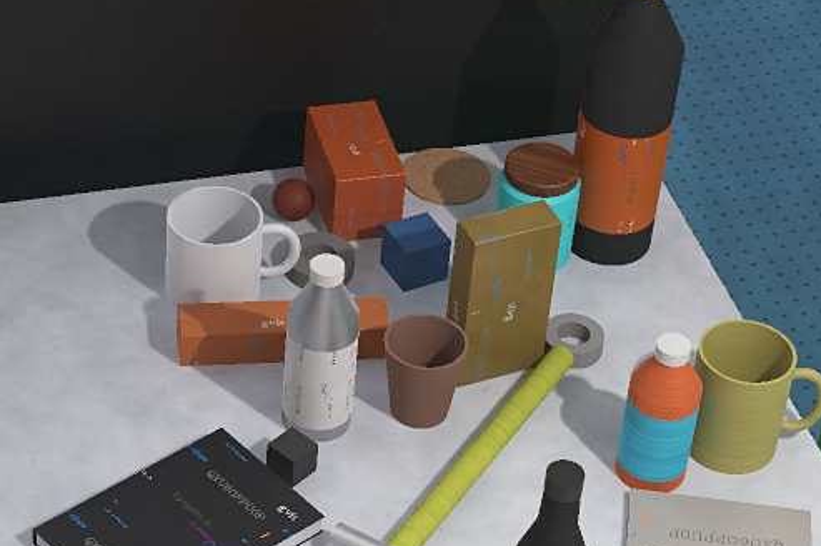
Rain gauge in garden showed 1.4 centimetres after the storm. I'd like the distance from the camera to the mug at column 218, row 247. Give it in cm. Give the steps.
Physical size ≈ 12.7 cm
Edges: (167, 247), (298, 247)
Apparent size = 298 − 167 = 131 px
Focal length ≈ 2620 px
Depth = focal length × physical size ÷ apparent size = 2620 × 12.7 ÷ 131 = 254.0 cm
